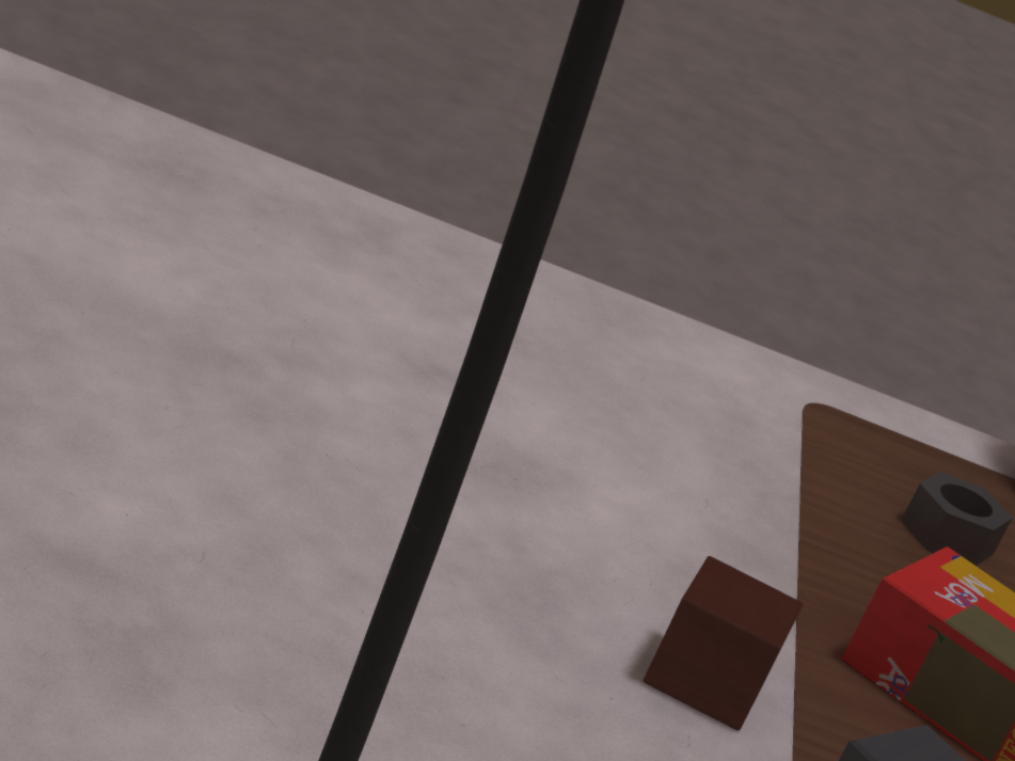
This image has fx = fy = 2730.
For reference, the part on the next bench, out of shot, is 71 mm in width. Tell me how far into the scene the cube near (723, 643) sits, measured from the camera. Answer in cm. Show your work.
True size ≈ 3.3 cm
Opposite edges: (672, 617), (770, 666)
Apparent size = √((770 - 672)² + (666 - 617)²) = 110 px
Distance from the camera = focal length × true size / apparent size = 2730 × 3.3 / 110 = 81.9 cm
